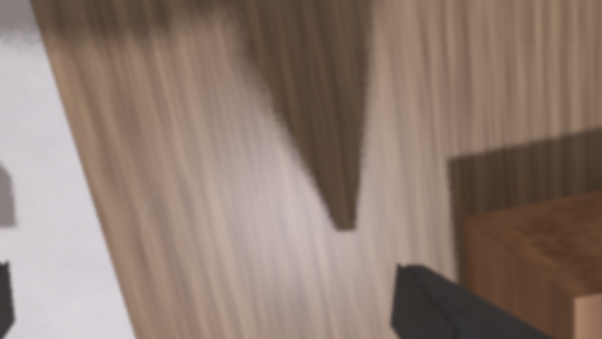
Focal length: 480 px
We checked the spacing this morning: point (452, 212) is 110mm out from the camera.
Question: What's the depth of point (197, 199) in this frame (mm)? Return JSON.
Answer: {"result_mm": 98}

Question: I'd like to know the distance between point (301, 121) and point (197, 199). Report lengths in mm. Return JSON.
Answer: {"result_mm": 26}

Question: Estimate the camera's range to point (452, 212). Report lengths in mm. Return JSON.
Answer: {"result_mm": 110}

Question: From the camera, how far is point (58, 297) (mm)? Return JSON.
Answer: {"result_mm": 98}

